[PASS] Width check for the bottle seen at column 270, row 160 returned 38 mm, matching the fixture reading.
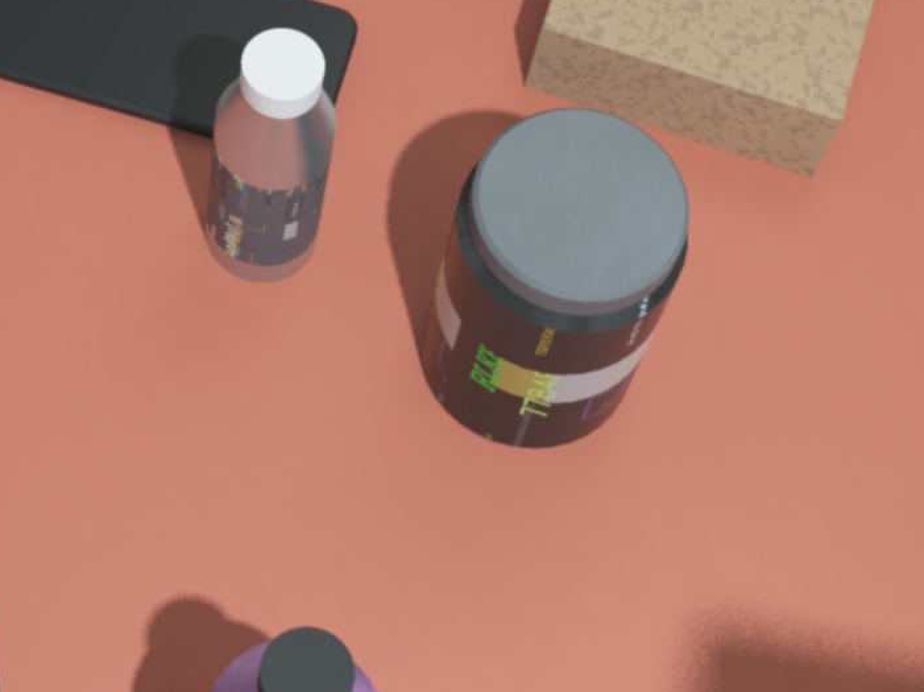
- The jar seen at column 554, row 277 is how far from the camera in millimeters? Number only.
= 790
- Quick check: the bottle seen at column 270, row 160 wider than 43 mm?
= no
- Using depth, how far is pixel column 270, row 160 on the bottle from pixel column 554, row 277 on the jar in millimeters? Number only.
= 105
